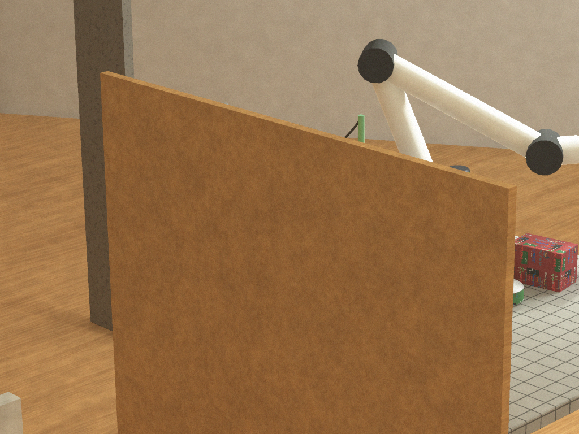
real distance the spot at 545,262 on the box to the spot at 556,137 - 0.28 m
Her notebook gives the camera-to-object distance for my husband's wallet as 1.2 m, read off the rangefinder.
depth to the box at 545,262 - 3.49 m
